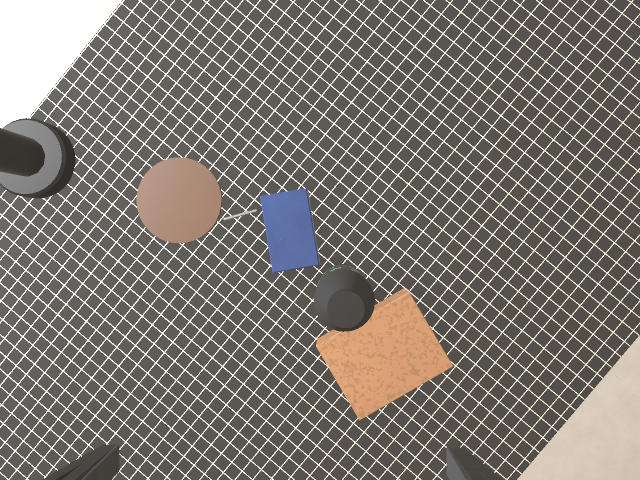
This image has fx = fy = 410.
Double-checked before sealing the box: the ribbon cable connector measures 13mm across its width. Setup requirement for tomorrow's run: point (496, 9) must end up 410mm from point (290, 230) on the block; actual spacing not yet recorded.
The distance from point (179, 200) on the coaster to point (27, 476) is 374mm.
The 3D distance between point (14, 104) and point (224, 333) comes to 1333mm.
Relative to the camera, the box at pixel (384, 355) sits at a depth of 440mm.
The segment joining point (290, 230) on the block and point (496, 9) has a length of 344mm.
